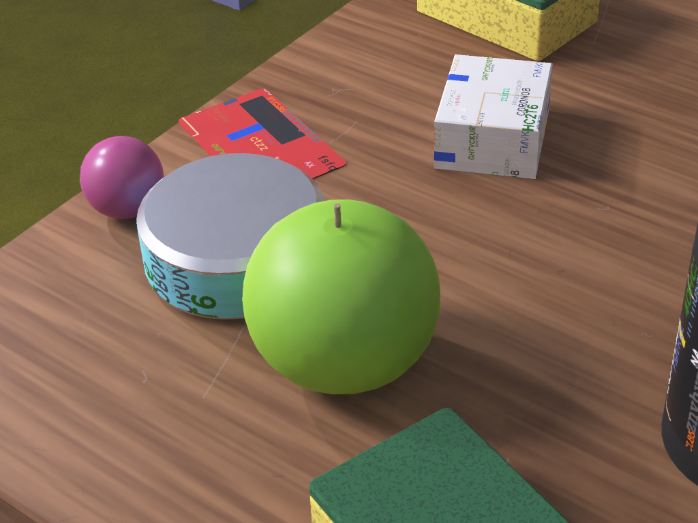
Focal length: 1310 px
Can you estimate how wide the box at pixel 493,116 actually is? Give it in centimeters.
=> approx. 5.3 centimetres
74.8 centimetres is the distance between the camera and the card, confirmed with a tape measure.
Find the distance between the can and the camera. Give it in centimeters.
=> approx. 62.5 centimetres
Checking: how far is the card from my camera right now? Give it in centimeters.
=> 74.8 centimetres
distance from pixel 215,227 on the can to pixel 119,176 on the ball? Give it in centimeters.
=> approx. 7.1 centimetres
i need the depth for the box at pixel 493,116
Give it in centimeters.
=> approx. 69.7 centimetres
